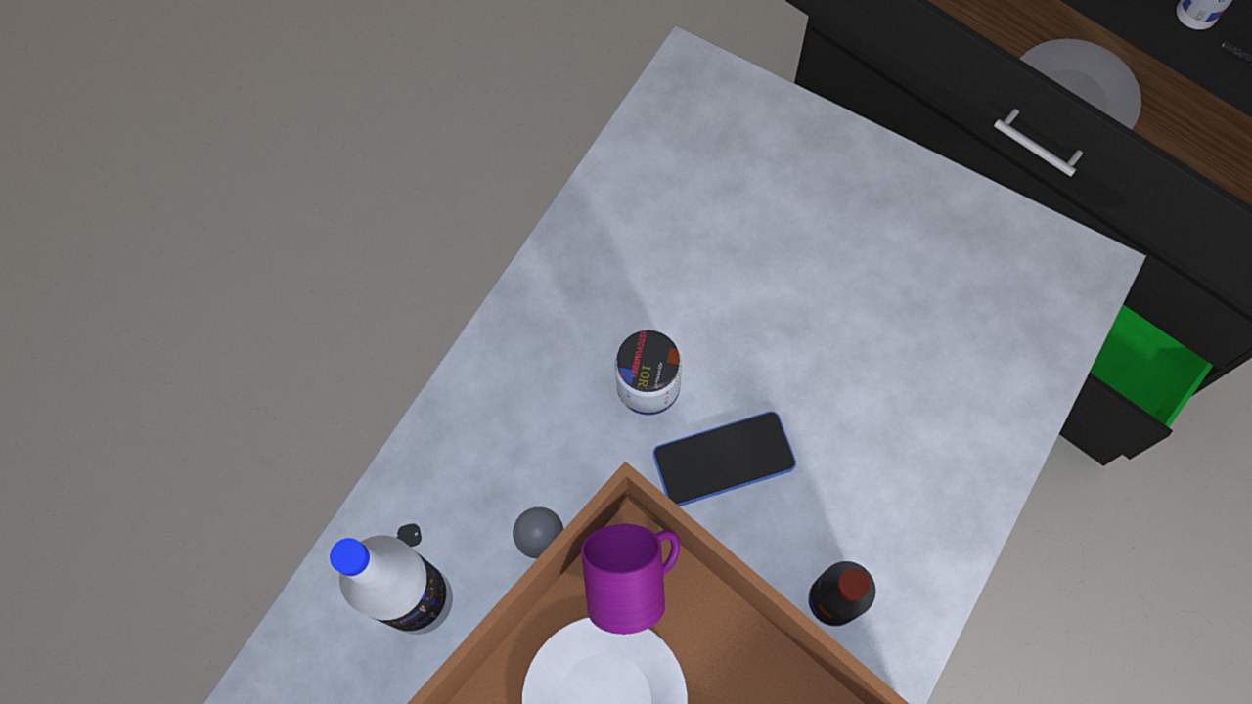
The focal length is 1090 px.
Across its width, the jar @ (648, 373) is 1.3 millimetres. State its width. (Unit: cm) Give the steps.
1.3 millimetres can't be right, so I'll go by the picture.
Depth ≈ 119.2 cm
Endpoints: (615, 373), (681, 373)
Apparent size = 681 - 615 = 66 px
Real size = depth × apparent size / focal length = 119.2 × 66 / 1090 = 7.2 cm
